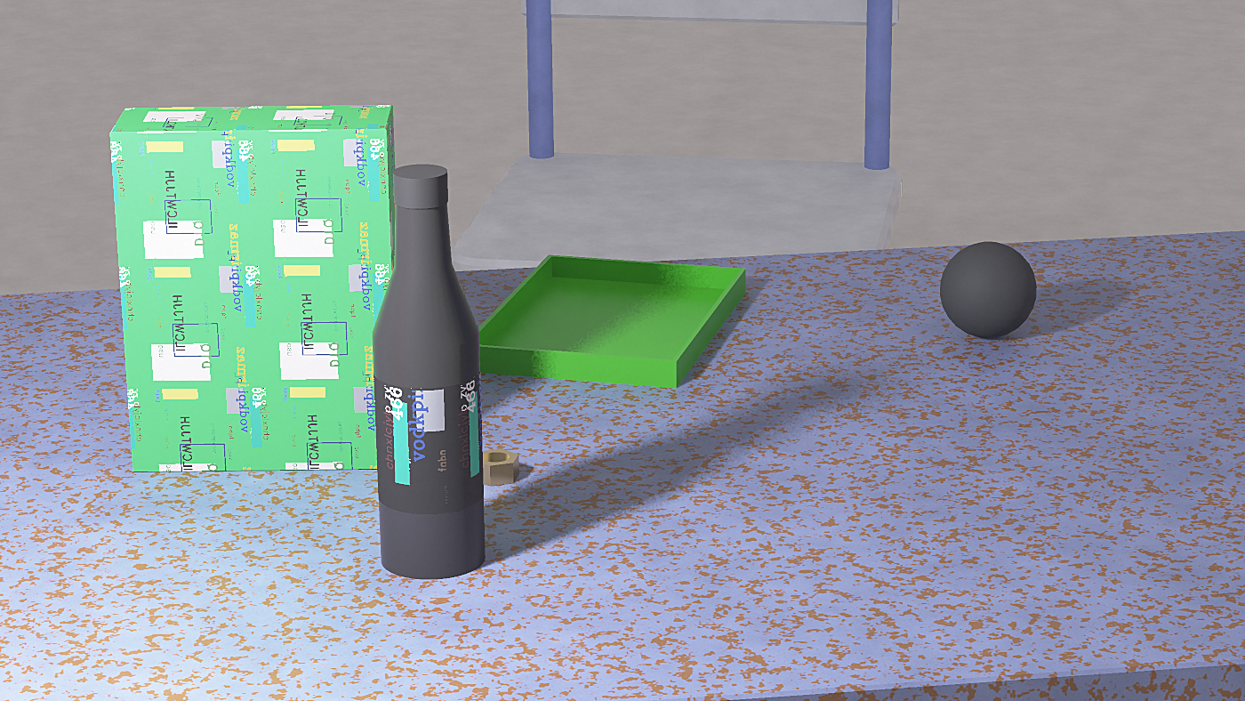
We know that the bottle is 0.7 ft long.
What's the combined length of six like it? 4.2 ft
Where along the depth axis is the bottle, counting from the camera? about 4.9 ft
